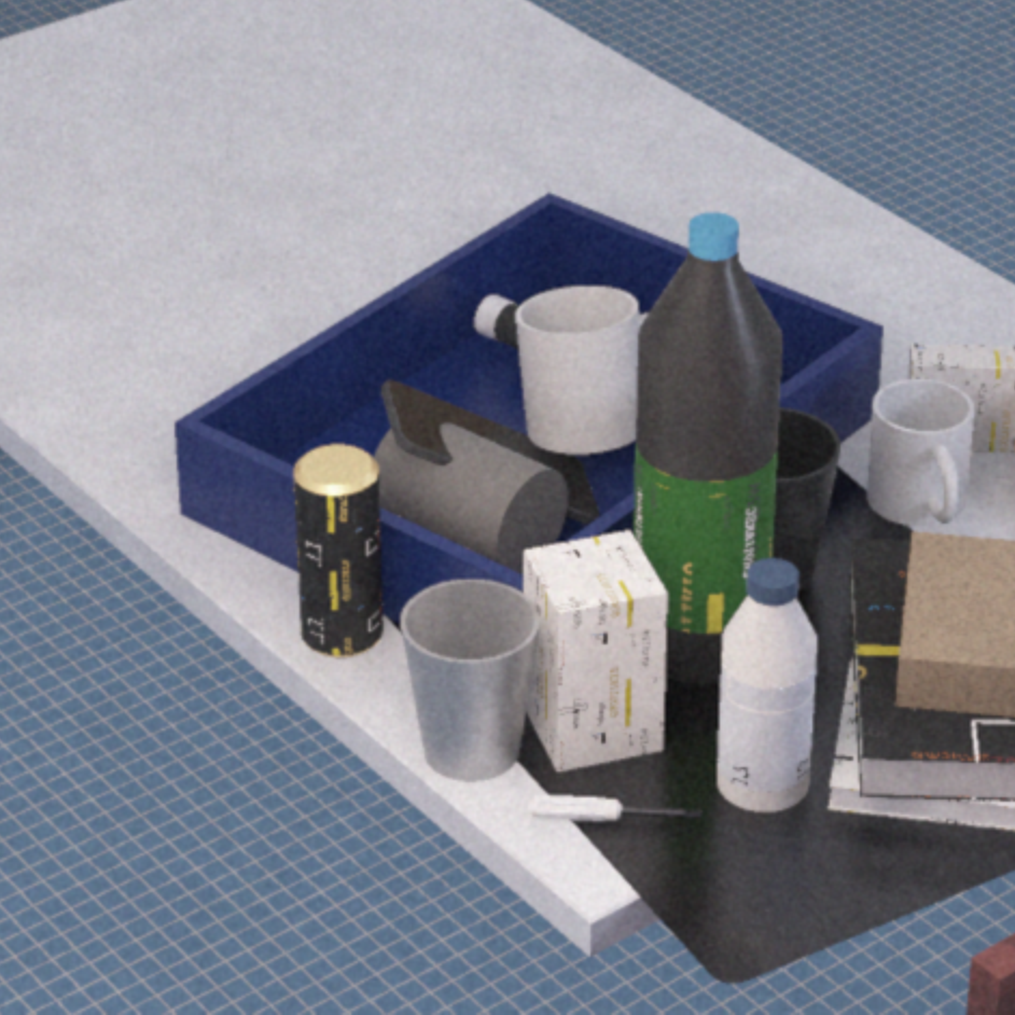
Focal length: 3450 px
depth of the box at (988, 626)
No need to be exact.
~2.1 meters
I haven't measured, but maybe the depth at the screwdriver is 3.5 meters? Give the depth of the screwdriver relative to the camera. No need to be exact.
~2.1 meters
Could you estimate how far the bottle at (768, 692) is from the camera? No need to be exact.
~2 meters
